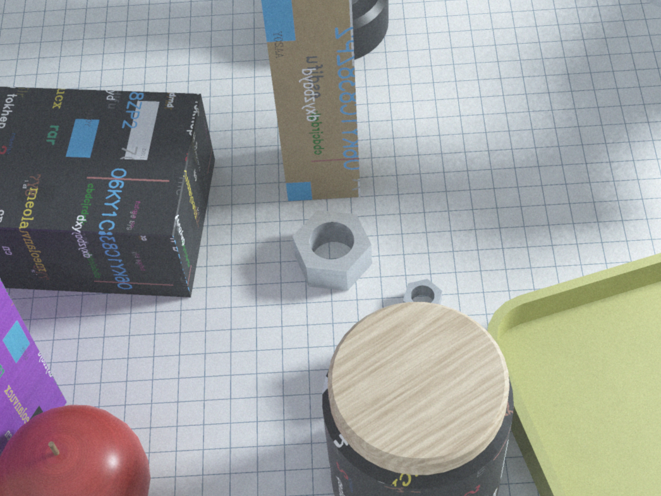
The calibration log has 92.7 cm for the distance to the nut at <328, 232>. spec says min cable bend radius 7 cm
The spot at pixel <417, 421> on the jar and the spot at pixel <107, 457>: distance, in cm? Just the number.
20.9

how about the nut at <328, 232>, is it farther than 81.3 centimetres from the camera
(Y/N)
Y

